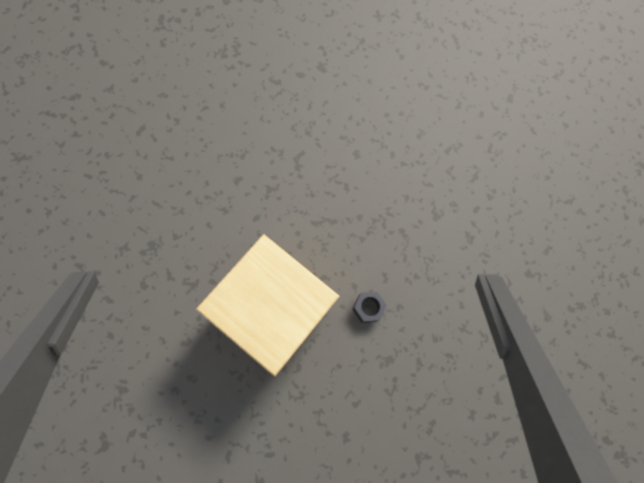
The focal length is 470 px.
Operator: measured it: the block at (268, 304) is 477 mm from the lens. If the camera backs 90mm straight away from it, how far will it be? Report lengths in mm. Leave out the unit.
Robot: 567
